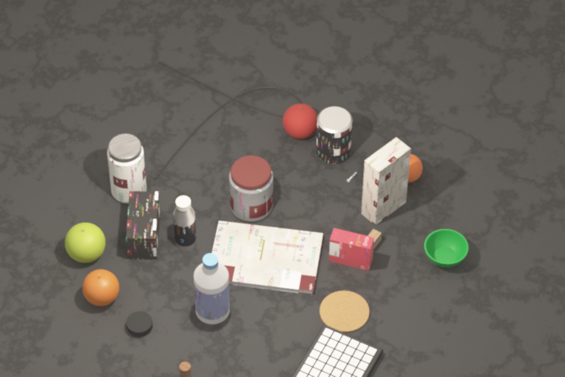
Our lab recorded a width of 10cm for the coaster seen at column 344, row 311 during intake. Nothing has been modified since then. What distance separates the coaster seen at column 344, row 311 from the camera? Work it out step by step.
Real size = 10.0 cm, as given
Edges: (322, 301), (366, 319)
Size in the image = sqrt((366 - 322)^2 + (319 - 301)^2) = 48 px
Focal length: about 1800 px
Distance = focal length * real size / size in the image = 1800 * 10.0 / 48 = 375.0 cm
